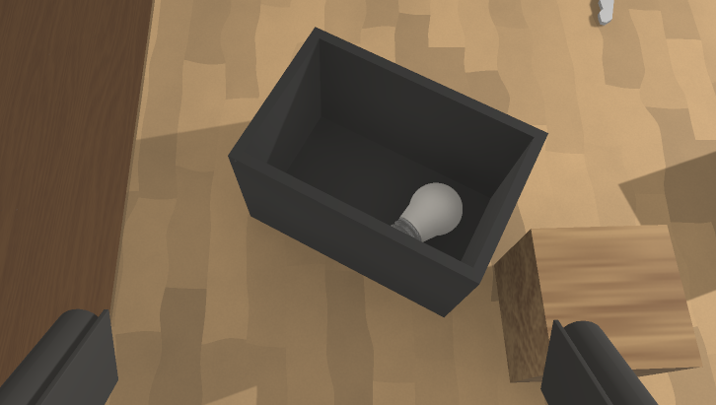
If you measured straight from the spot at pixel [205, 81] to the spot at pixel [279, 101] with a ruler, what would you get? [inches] In the real scene, the spot at pixel [205, 81] and the spot at pixel [279, 101] are separated by 3.4 in, point to point.
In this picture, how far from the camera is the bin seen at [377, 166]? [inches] The bin seen at [377, 166] sits 10.4 in from the camera.
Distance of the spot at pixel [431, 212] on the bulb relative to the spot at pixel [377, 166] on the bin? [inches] In the real scene, the spot at pixel [377, 166] on the bin and the spot at pixel [431, 212] on the bulb are separated by 1.6 in, point to point.
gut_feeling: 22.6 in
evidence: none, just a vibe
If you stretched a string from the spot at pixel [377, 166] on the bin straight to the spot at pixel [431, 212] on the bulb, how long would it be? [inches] Going straight from the spot at pixel [377, 166] on the bin to the spot at pixel [431, 212] on the bulb covers 1.6 in.
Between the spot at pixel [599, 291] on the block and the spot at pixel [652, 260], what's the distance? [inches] The direct distance between the spot at pixel [599, 291] on the block and the spot at pixel [652, 260] works out to 0.9 in.
